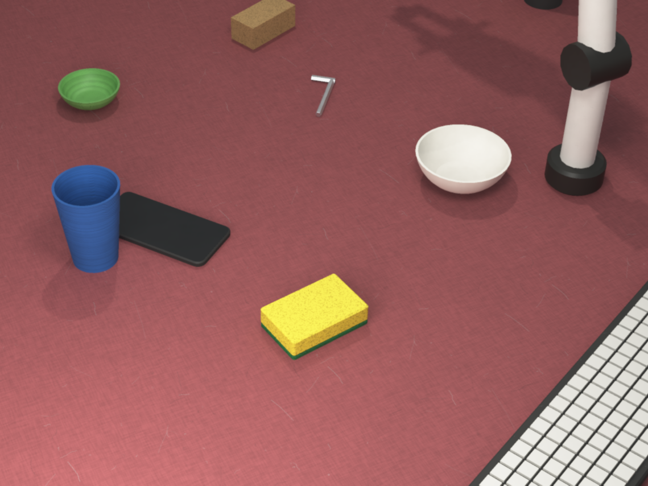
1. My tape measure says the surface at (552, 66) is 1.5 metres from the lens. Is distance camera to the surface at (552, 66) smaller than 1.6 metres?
Yes
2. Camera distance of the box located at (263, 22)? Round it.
1.5 metres
